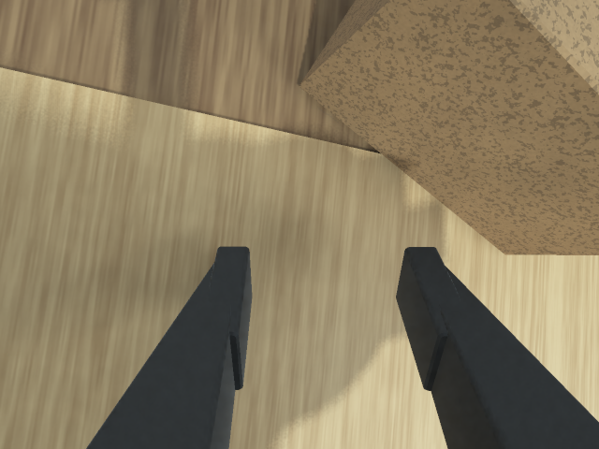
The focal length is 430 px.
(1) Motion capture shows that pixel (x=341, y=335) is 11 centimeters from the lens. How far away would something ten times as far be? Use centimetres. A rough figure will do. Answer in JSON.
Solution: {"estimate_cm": 110}
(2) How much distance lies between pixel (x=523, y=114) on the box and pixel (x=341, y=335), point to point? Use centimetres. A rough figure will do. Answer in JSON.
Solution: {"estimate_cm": 6}
